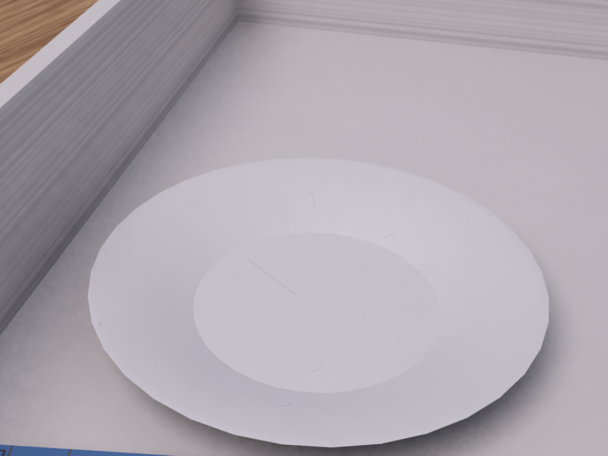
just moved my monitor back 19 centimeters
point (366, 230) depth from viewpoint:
33.4 centimeters.
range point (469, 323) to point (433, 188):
7 centimeters.
